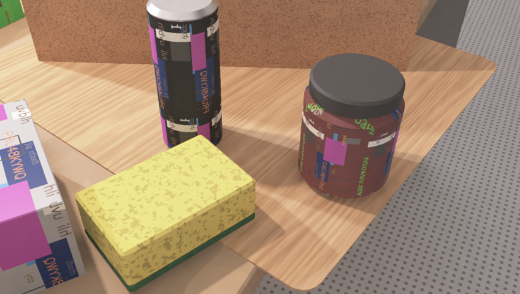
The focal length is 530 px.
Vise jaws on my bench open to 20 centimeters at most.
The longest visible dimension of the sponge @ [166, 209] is 11 centimeters.
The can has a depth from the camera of 40 centimeters.
